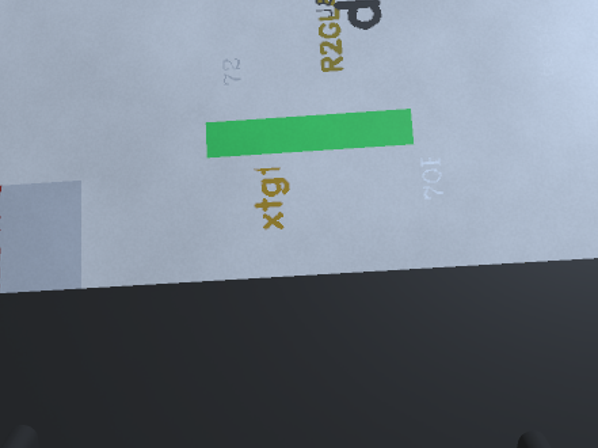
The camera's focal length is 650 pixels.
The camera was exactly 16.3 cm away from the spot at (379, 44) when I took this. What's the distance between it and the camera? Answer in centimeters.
16.3 cm.
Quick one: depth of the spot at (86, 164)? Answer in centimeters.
15.9 cm.
